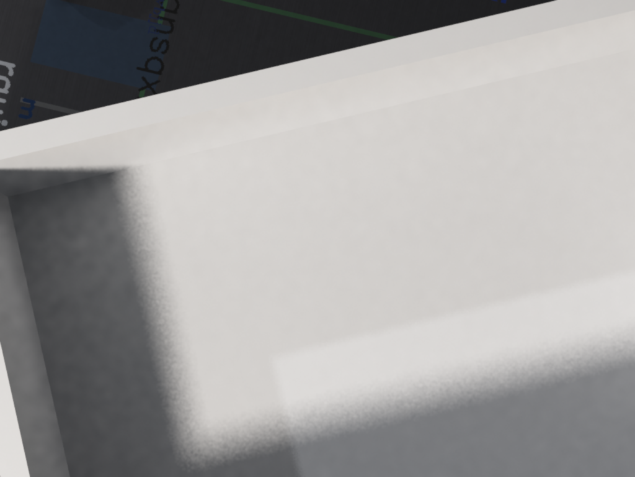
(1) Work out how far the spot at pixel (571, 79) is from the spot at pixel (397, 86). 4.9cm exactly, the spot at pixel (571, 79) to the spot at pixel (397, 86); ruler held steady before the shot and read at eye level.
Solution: Straight line: 4.9cm.
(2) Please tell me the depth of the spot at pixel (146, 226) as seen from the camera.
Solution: Depth: 36.9cm.
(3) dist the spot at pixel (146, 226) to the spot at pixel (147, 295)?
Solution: Straight line: 1.6cm.
